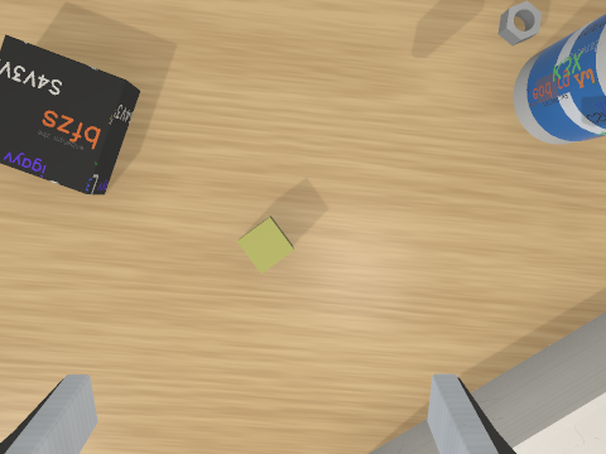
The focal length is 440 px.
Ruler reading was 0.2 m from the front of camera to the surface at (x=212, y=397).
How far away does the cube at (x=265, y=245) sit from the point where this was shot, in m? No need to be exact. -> That's 0.18 m.
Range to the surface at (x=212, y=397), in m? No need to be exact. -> No need to estimate: it's 0.2 m.
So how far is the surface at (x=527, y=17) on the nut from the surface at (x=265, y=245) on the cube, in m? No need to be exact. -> It comes to 0.15 m.
